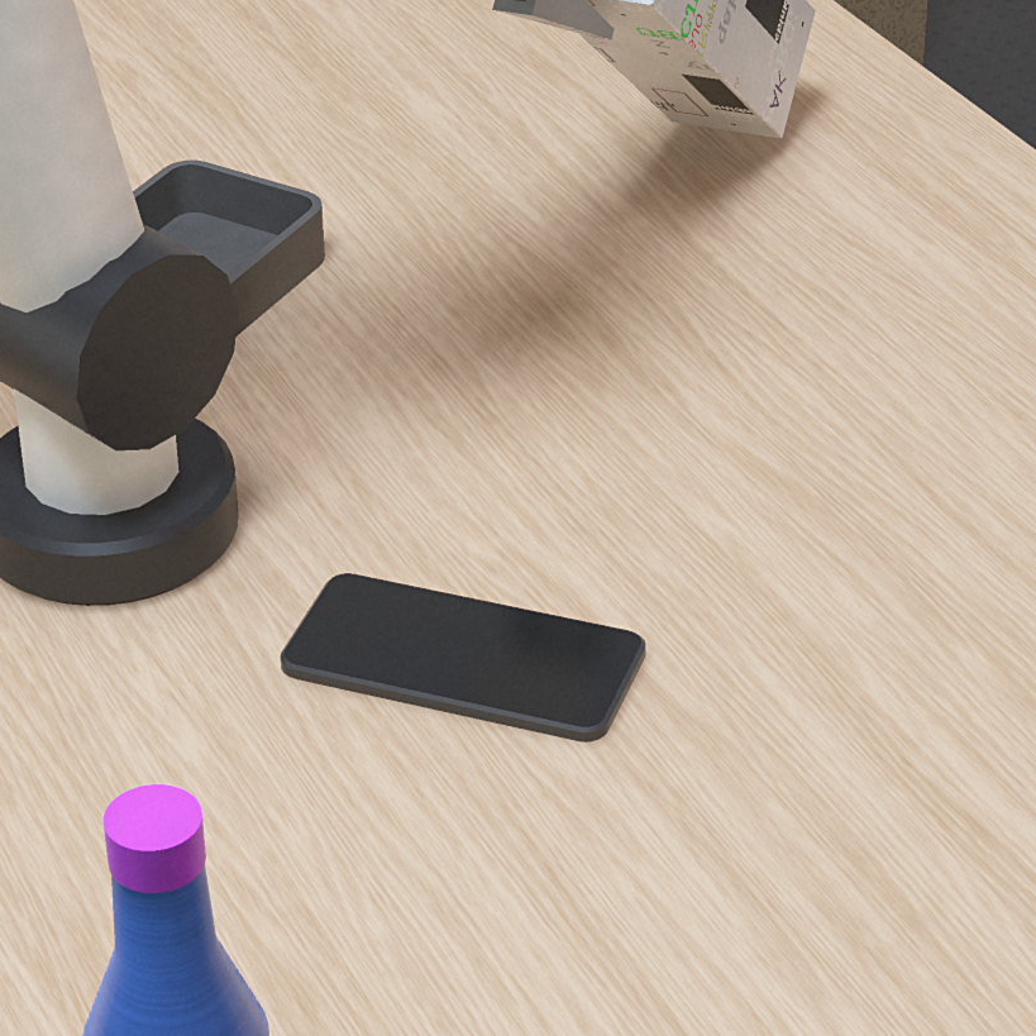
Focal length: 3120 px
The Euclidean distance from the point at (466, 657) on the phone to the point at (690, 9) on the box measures 0.4 m.
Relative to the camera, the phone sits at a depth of 1.3 m.
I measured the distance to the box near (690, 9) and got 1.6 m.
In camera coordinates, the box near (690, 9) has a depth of 1.6 m.
